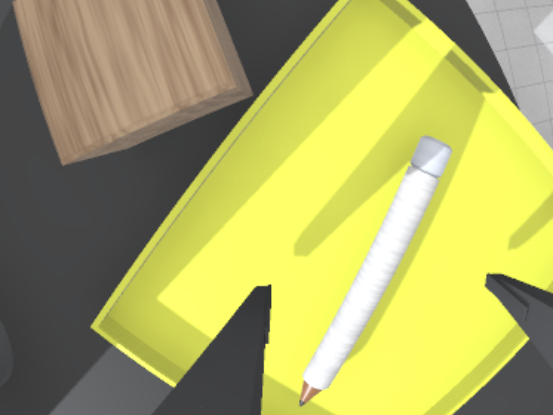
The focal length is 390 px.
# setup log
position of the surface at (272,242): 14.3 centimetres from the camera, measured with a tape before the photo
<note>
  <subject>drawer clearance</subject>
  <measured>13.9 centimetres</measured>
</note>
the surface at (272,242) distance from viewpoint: 14.3 centimetres
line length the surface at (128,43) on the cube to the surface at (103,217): 8.4 centimetres
